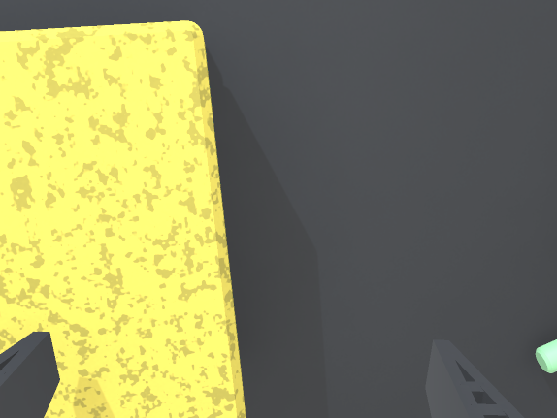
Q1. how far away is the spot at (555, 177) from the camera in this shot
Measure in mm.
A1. Around 164 mm.

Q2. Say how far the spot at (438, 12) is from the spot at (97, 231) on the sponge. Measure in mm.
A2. Around 103 mm.

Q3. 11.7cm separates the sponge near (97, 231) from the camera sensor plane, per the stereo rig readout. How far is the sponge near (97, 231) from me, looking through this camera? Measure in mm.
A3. 117 mm.

